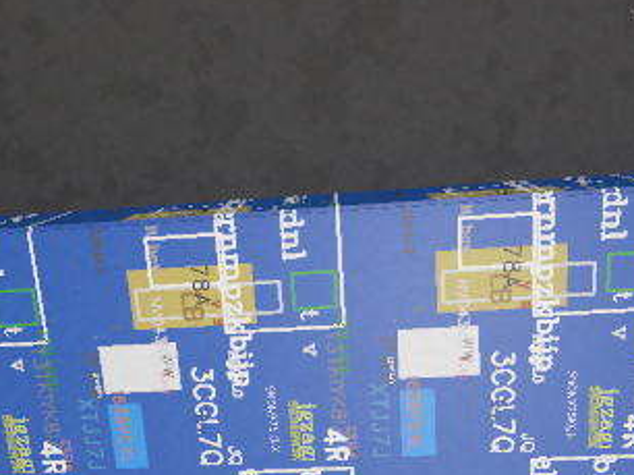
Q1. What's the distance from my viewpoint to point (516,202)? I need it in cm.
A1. It's about 14.8 cm away.

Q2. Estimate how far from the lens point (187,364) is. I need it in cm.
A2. 15.5 cm from the camera.

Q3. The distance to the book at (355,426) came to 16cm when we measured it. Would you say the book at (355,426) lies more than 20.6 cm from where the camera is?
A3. no

